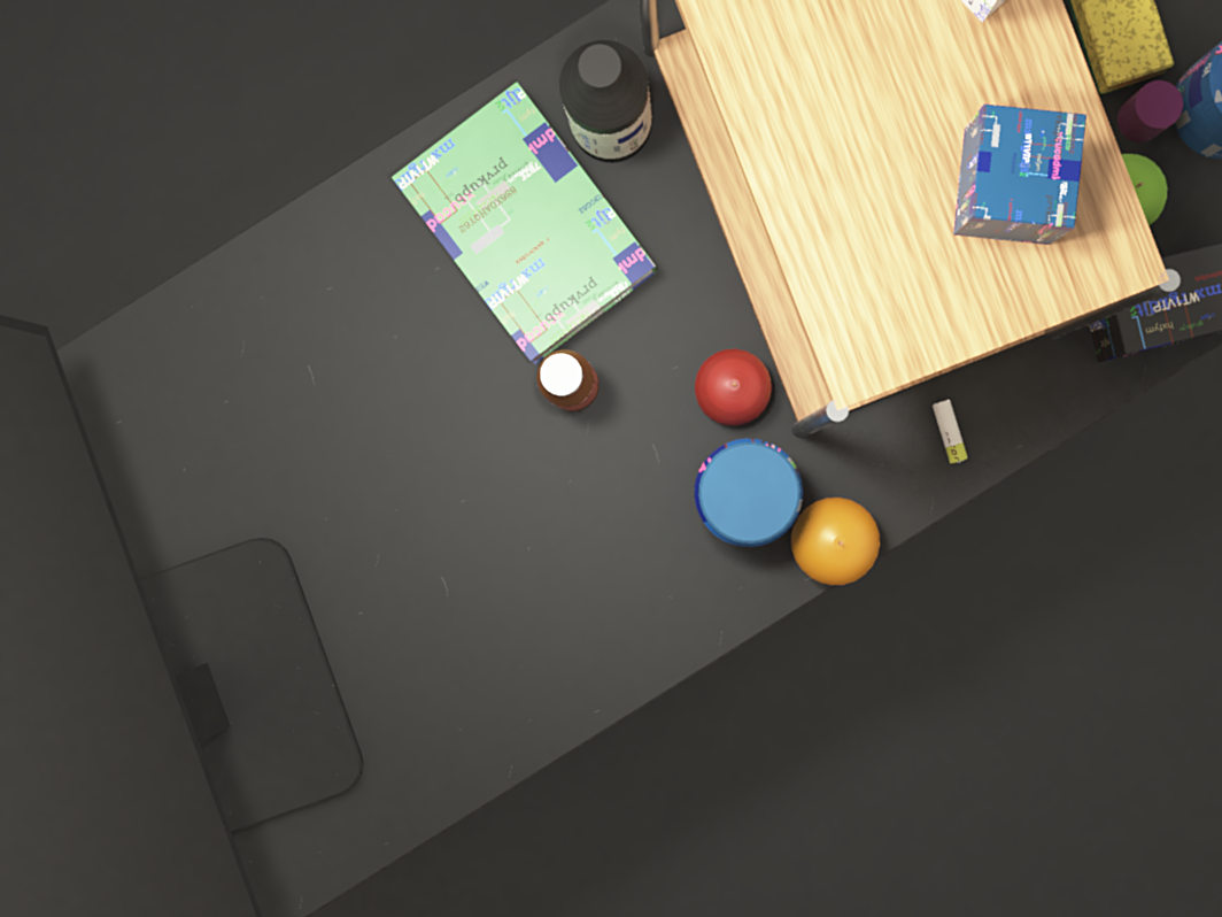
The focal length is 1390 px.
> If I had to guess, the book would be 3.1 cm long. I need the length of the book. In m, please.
0.185
